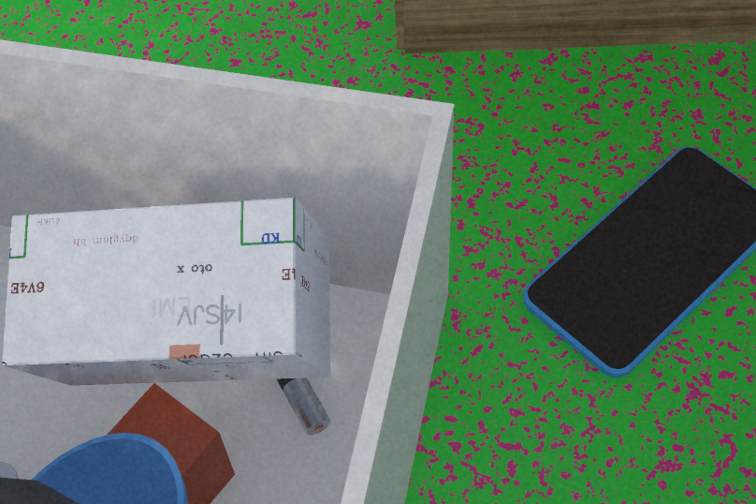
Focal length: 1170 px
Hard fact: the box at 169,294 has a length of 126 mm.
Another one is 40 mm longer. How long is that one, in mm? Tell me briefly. Going by the figure you gave, it's 166 mm.
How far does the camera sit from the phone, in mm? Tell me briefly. 549 mm from the camera.
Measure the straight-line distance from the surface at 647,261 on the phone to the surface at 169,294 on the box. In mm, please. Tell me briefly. Straight line: 243 mm.
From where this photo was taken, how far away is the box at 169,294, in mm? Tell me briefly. The depth is 429 mm.
